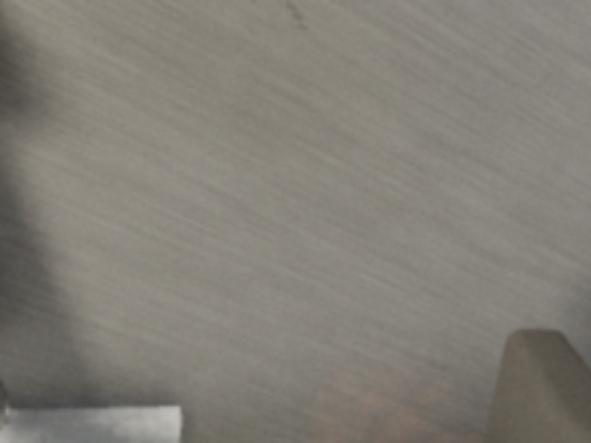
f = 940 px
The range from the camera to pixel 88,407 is 159 millimeters.
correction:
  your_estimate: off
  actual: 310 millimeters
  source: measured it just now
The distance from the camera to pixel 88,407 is 310 millimeters.
